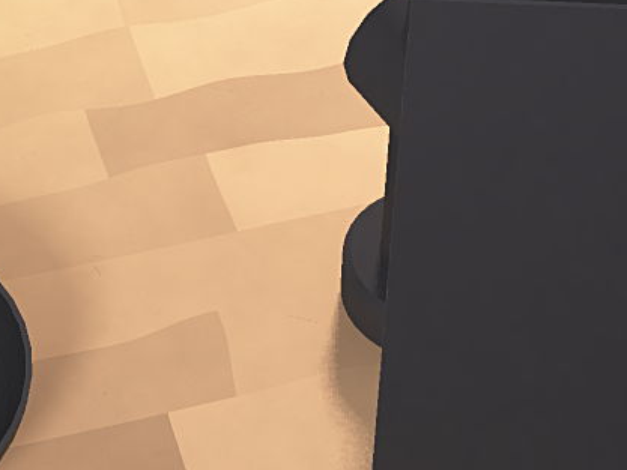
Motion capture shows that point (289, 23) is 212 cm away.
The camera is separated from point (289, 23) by 212 cm.
